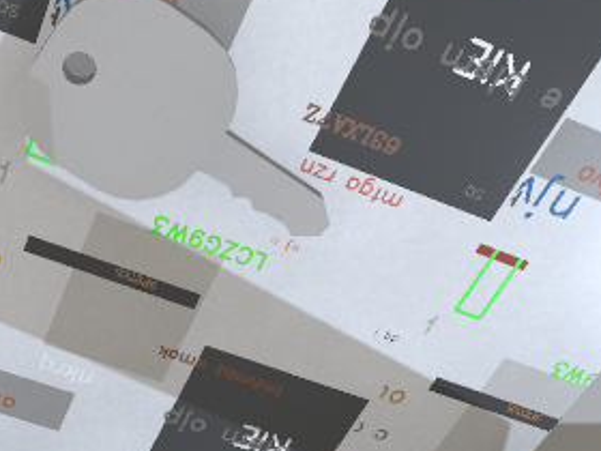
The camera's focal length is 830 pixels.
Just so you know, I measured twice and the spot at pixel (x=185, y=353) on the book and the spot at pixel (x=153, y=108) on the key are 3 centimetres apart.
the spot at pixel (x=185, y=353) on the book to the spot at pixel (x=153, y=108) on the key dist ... 3 centimetres
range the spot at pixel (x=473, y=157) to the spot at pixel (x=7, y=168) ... 5 centimetres
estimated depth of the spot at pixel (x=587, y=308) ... 10 centimetres
